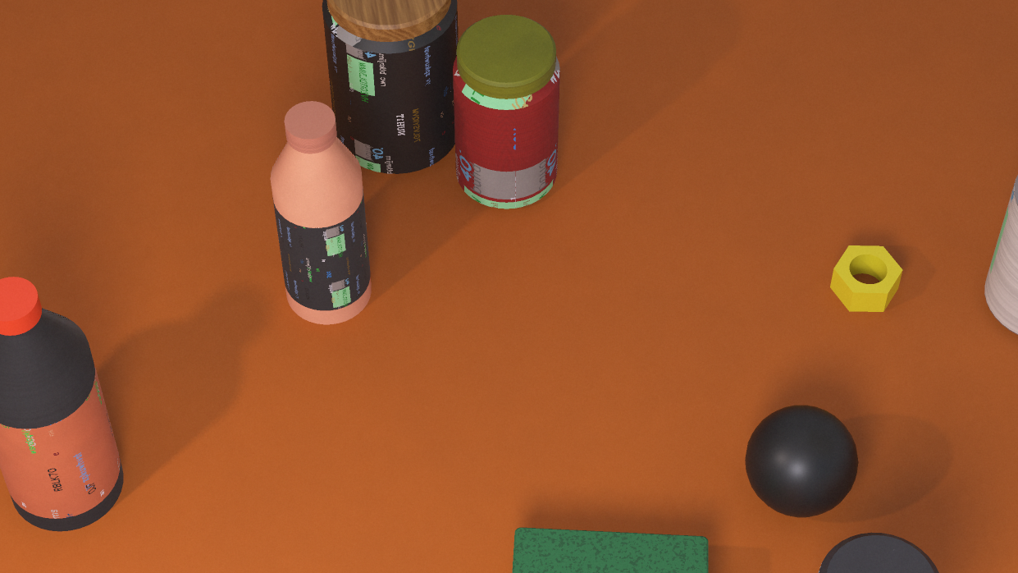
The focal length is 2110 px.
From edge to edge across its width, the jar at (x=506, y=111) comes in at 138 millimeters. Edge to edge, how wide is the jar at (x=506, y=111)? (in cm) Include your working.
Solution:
Real size = 13.8 cm, as given
No estimate is needed, so the answer is 13.8 cm.
